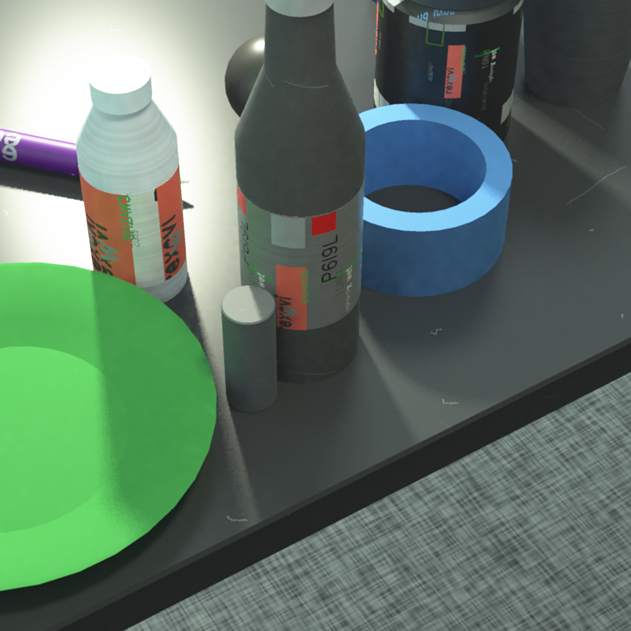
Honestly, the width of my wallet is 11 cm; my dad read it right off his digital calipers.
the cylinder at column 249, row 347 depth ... 74.7 cm
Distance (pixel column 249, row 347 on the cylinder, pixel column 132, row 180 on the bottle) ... 10.2 cm
